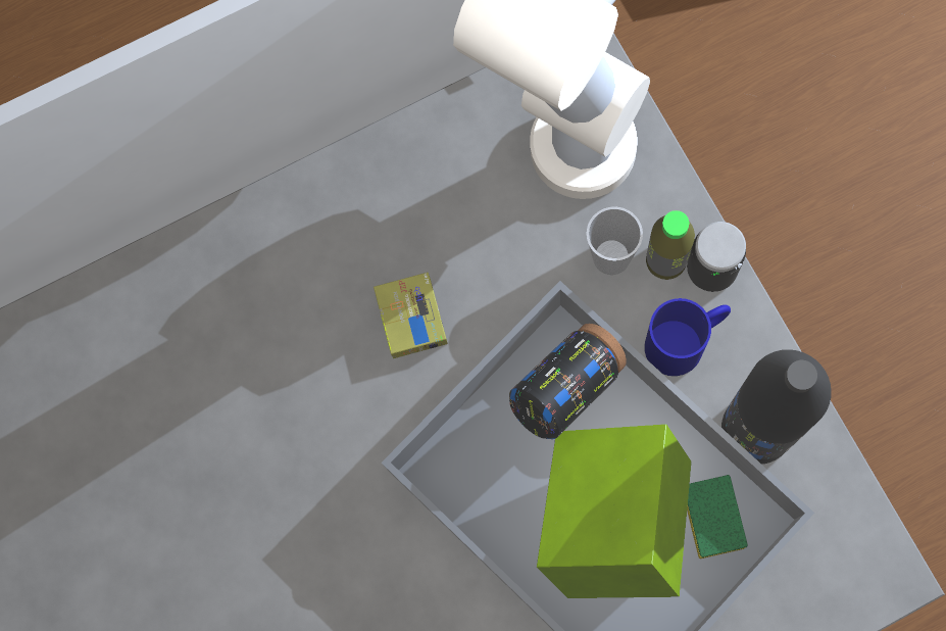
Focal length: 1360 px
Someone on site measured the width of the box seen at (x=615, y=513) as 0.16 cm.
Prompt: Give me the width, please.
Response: Roughly 0.16 meters. The 0.16 cm figure must have the wrong number or unit.

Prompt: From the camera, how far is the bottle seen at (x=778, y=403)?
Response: 1.39 meters.

